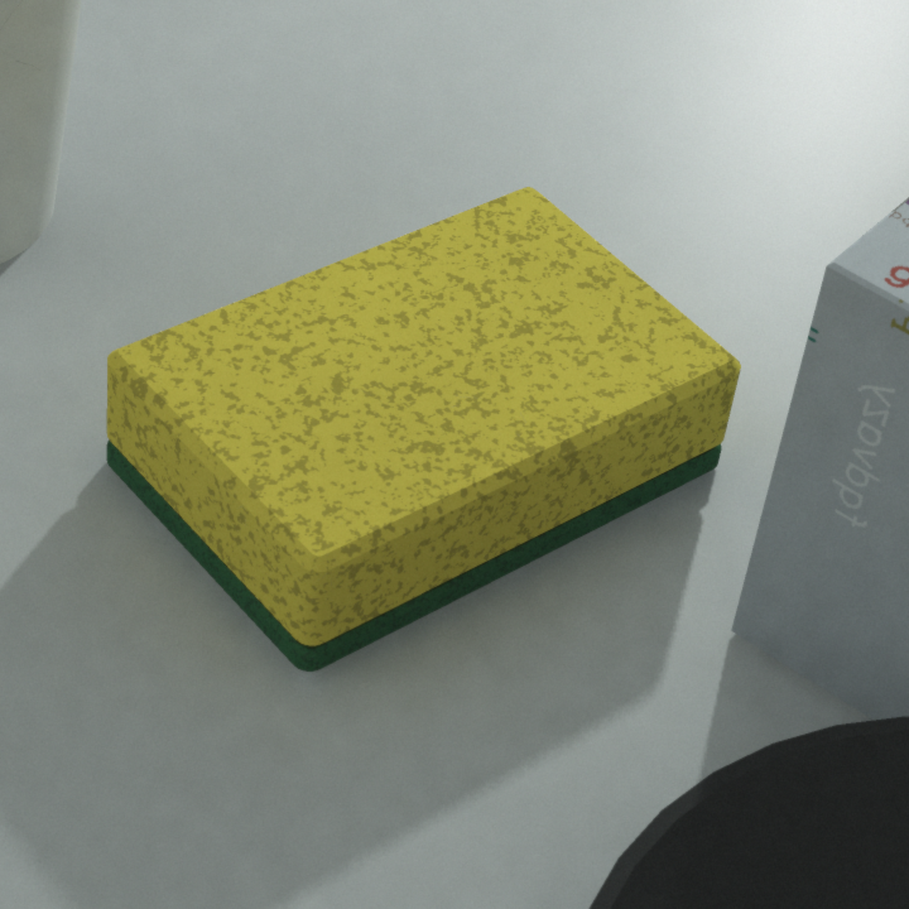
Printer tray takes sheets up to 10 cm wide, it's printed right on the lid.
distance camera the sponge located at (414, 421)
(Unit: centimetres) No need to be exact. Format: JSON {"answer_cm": 45}
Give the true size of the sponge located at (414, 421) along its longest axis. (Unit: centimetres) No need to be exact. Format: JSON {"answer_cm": 11}
